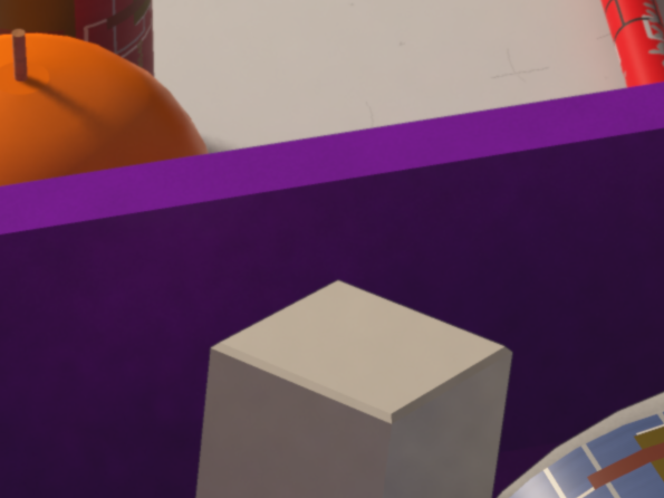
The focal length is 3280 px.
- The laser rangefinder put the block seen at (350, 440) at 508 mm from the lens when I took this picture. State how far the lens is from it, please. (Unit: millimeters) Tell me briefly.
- The depth is 508 mm.
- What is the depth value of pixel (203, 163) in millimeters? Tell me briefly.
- 580 mm from the camera.
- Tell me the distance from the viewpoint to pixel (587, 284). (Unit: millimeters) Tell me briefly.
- The camera is 608 mm from pixel (587, 284).
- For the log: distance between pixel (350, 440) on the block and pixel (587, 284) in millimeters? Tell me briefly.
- It comes to 112 mm.
